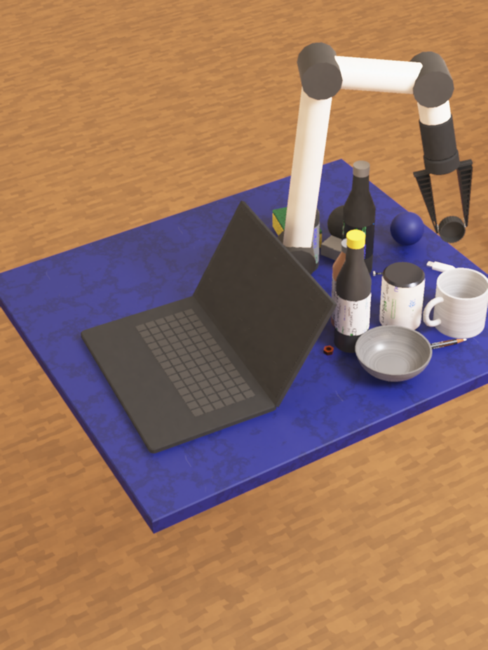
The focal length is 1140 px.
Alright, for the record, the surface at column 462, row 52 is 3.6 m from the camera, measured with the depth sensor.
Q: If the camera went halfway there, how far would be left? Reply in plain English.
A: Going by the figure you gave, it's 1.8 m.
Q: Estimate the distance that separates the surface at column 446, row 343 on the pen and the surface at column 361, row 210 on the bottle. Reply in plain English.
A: A straight line from the surface at column 446, row 343 on the pen to the surface at column 361, row 210 on the bottle would be 0.21 m long.
